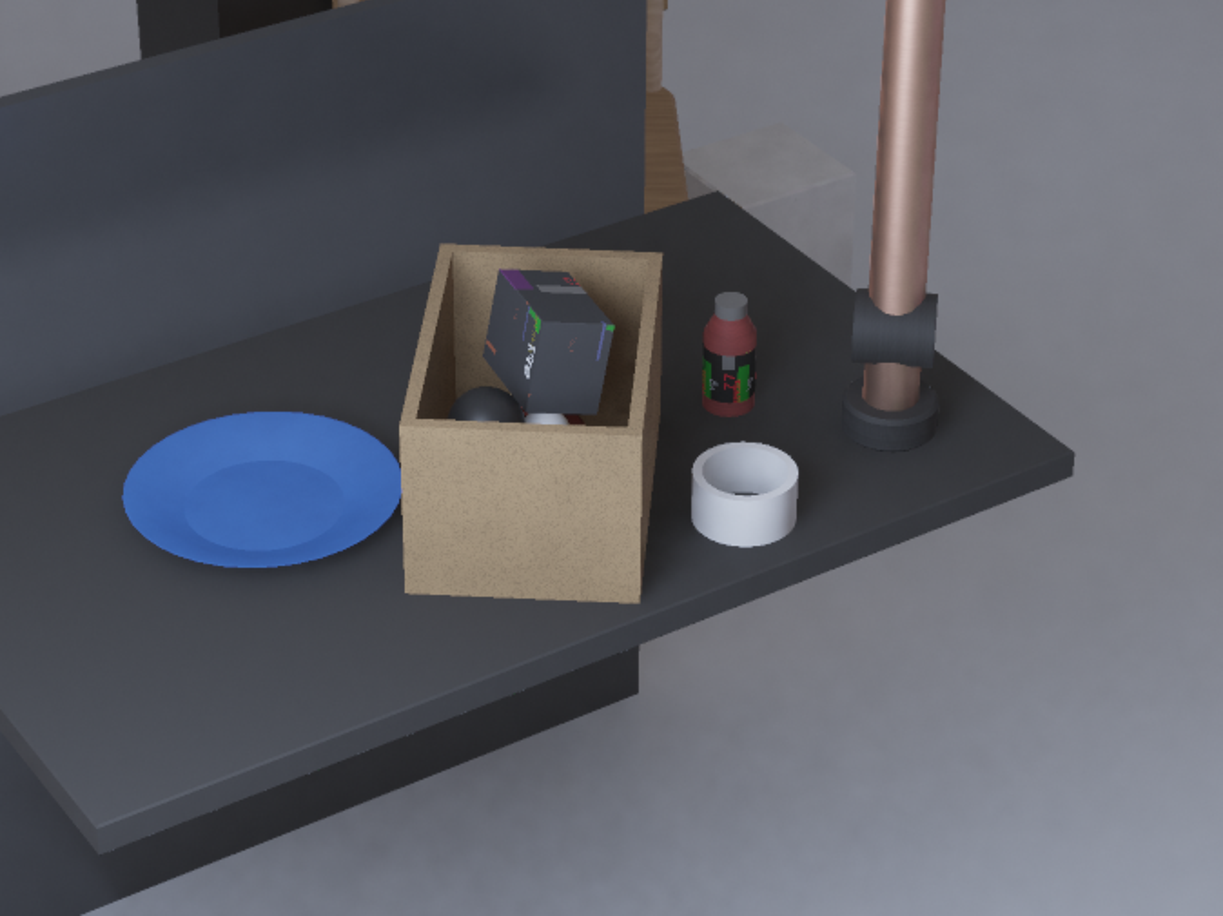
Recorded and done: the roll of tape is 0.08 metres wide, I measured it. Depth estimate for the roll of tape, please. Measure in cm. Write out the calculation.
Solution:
Actual span = 8.0 cm (as stated)
Opposite edges: (692, 494), (795, 494)
Span in pixels = 795 - 692 = 103 px
Focal length ≈ 3360 px
Distance = focal length * actual span / span in pixels = 3360 * 8.0 / 103 = 261.0 cm
